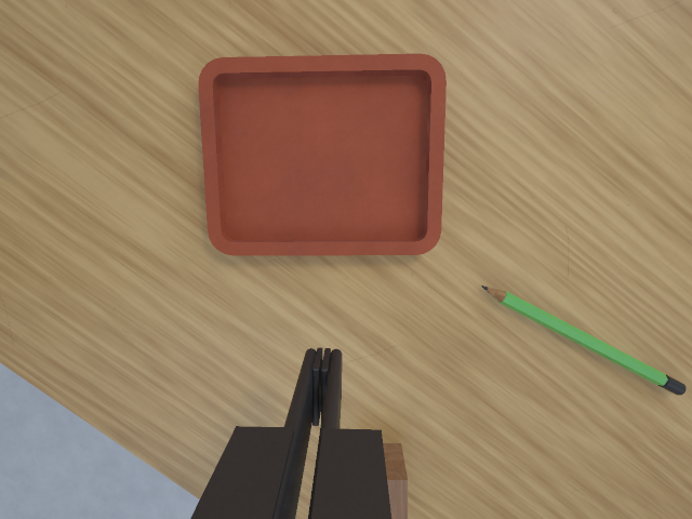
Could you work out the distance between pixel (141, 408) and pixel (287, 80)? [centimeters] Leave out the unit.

20.4

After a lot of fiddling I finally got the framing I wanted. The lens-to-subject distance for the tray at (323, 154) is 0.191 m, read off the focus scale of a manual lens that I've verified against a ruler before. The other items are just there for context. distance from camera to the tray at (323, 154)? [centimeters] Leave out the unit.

19.1

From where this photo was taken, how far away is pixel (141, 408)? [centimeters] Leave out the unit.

22

